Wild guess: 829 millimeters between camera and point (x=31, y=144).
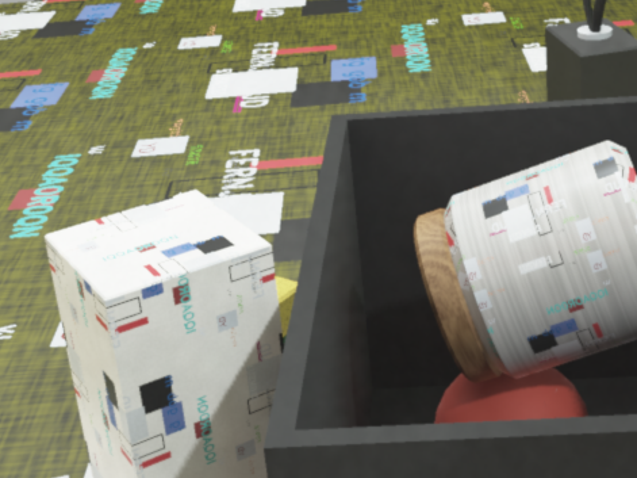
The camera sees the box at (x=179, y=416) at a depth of 497 millimeters.
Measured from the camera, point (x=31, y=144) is 1166 millimeters away.
